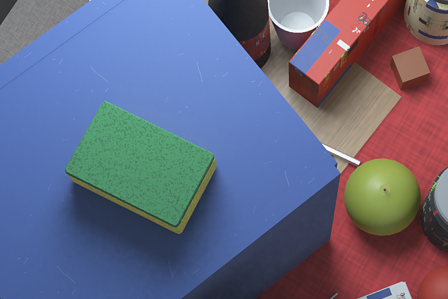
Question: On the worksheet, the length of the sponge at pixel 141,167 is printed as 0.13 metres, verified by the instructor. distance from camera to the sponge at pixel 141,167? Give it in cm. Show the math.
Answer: True size = 13.0 cm, as given
Endpoints: (83, 137), (200, 196)
Apparent size = sqrt((200 - 83)**2 + (196 - 137)**2) = 131 px
Focal length ~ 1260 px
Depth = focal length * true size / apparent size = 1260 * 13.0 / 131 = 125.0 cm
